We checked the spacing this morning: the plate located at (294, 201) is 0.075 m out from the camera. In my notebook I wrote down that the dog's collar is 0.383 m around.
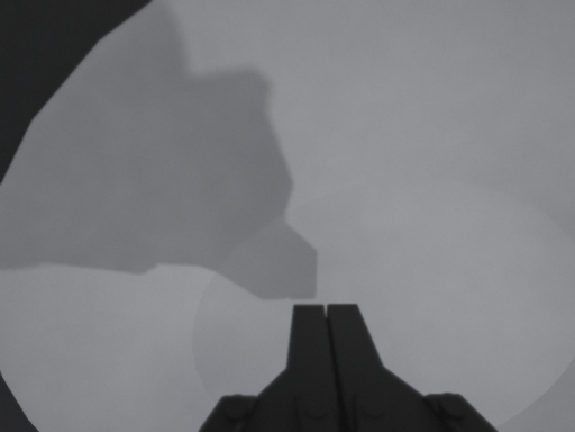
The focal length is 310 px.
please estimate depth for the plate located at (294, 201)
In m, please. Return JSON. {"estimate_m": 0.075}
